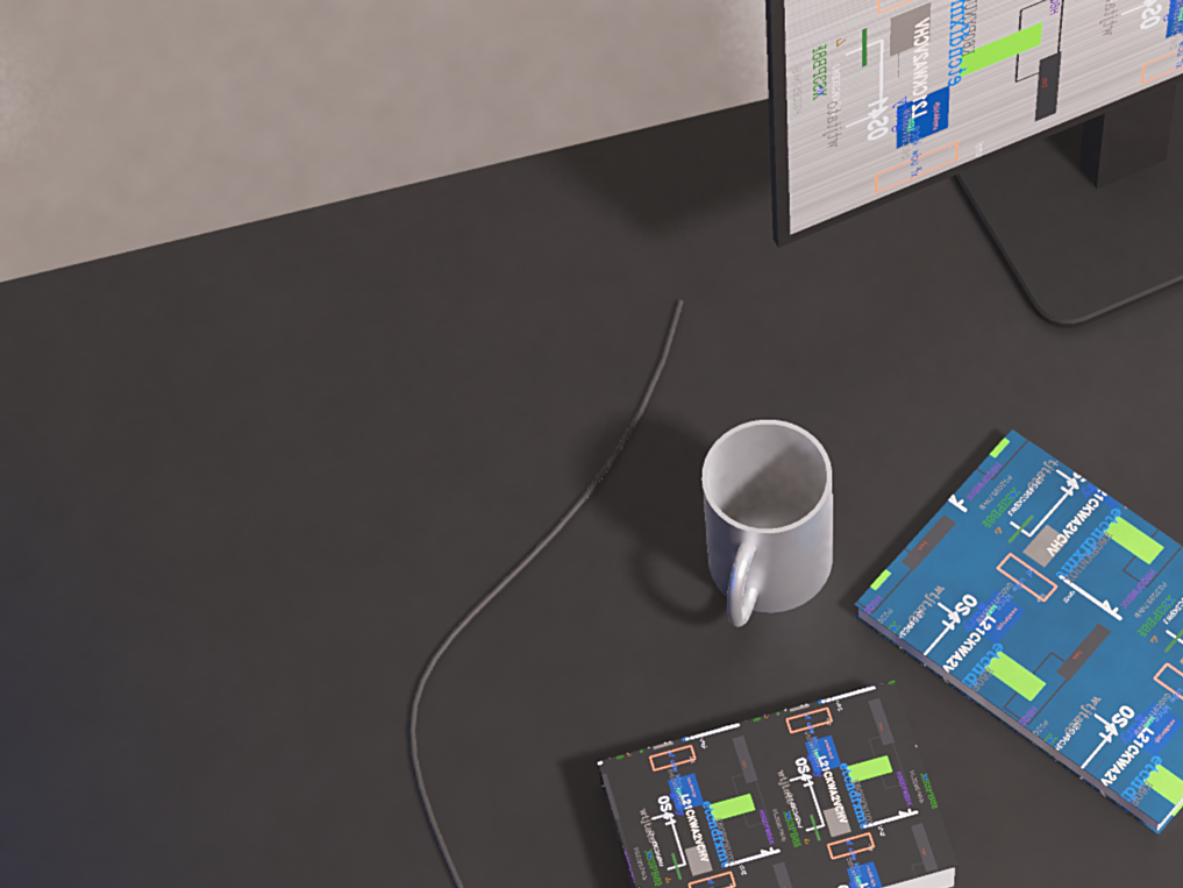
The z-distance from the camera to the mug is 2.41 metres.
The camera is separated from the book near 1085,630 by 2.35 metres.
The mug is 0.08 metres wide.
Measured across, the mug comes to 0.08 metres.
